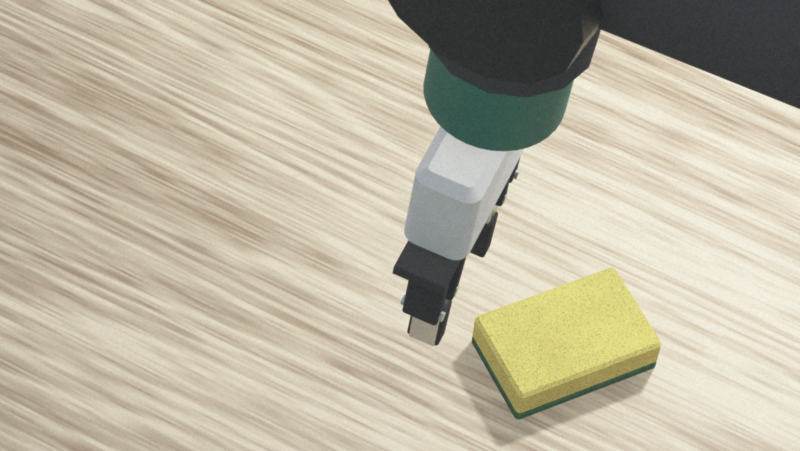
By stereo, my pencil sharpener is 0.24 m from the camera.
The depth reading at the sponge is 1.29 m.
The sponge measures 0.06 m across.
